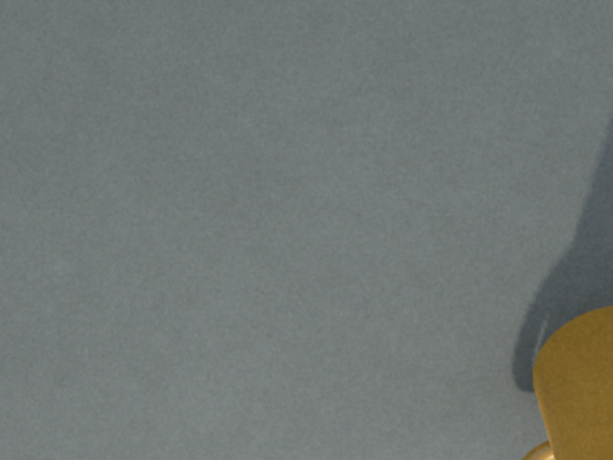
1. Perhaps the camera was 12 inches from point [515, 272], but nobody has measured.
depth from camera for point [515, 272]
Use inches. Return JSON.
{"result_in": 15}
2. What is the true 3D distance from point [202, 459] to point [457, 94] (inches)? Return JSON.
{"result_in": 10}
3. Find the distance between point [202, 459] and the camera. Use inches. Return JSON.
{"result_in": 17}
